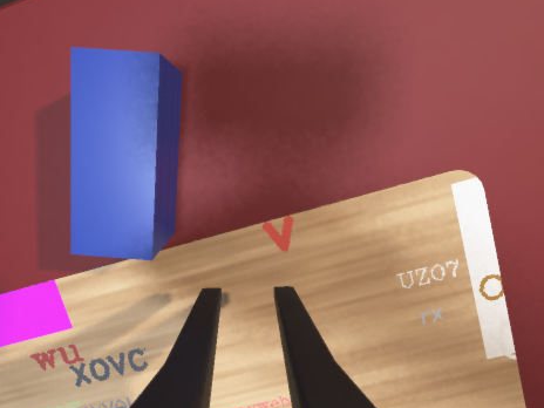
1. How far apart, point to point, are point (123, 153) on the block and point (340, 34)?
about 9 centimeters
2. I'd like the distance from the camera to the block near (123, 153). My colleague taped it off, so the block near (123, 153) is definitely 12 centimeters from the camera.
12 centimeters
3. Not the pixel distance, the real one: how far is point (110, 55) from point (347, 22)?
about 8.4 centimeters
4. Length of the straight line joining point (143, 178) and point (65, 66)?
about 6.5 centimeters
